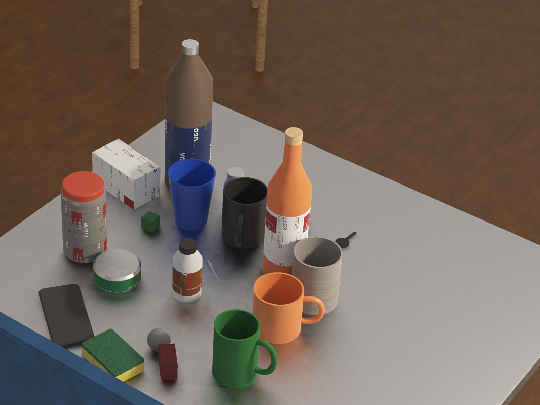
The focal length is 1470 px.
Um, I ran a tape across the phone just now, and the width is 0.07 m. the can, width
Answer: about 0.08 m
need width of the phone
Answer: 0.07 m
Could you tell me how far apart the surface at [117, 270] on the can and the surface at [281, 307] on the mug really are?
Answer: about 0.31 m
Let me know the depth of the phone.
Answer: about 2.47 m
